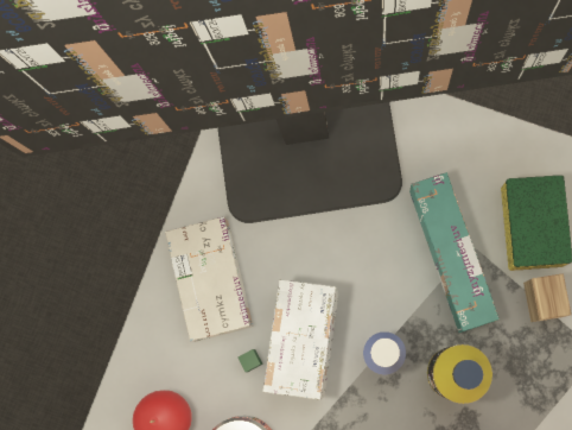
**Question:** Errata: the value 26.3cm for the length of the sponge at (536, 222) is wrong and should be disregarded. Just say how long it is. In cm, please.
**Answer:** 10.9 cm

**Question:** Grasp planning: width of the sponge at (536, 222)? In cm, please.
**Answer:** 7.4 cm

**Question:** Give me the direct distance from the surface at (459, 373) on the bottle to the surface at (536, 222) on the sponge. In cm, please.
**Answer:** 22.8 cm

